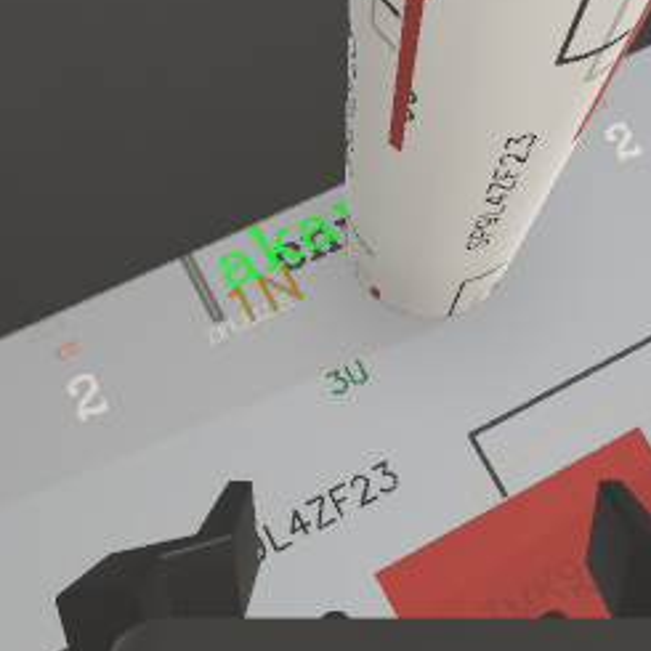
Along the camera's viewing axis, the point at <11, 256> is 58.9 centimeters out.
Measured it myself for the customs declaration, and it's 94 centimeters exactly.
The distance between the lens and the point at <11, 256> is 94 centimeters.
